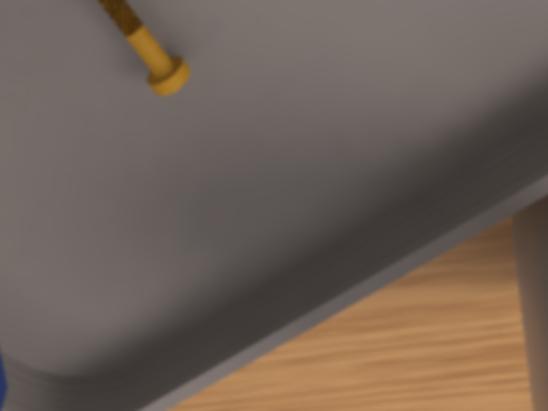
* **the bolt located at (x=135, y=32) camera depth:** 201mm.
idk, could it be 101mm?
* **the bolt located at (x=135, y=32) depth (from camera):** 201mm.
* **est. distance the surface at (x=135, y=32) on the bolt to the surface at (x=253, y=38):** 26mm.
